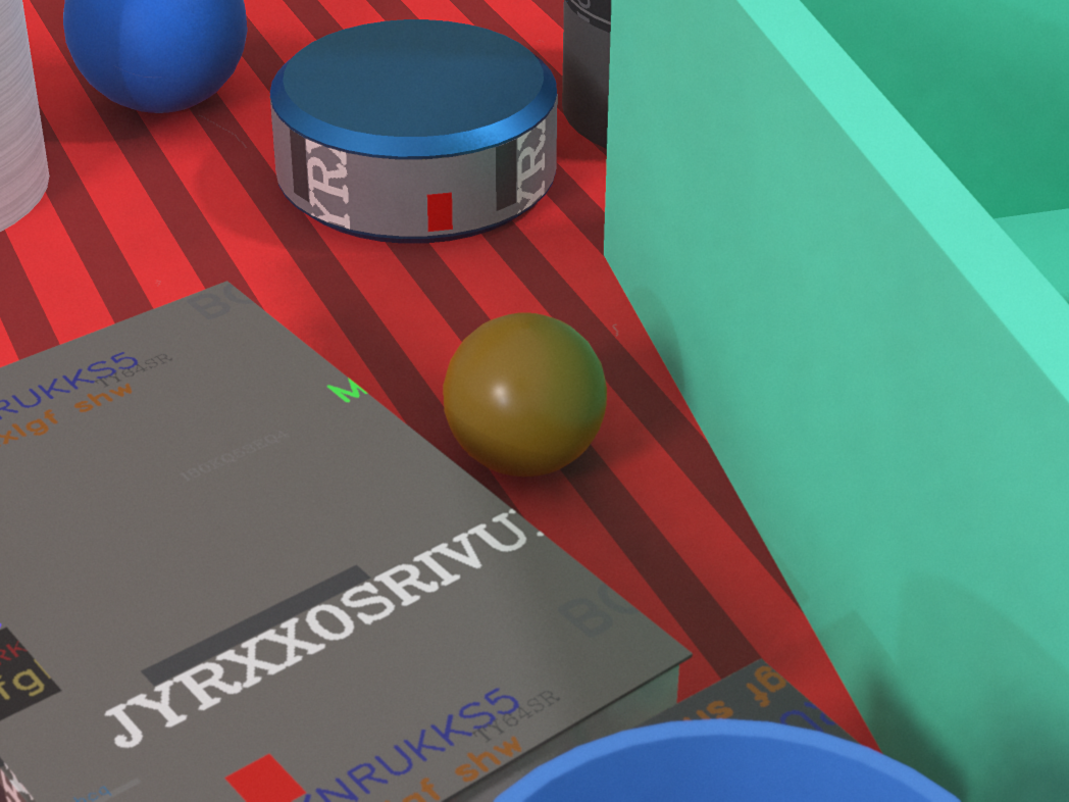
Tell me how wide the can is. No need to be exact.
Approx. 8 cm.
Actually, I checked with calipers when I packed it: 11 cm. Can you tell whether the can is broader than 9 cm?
Yes.
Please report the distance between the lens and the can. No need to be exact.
Approx. 74 cm.
